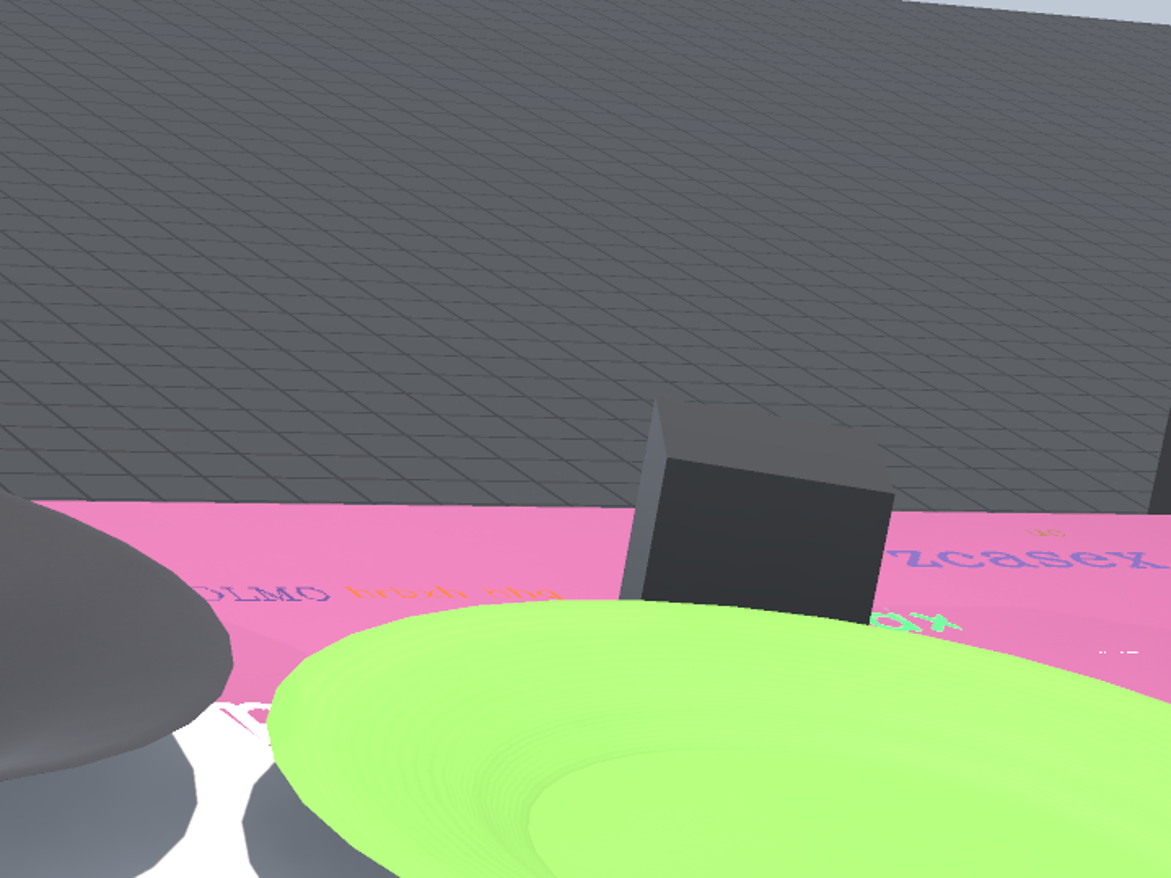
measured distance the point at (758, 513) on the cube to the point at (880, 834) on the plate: 3 inches
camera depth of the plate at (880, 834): 25.7 inches
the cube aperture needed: 1.6 inches
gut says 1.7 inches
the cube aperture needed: 1.6 inches
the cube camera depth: 27.8 inches
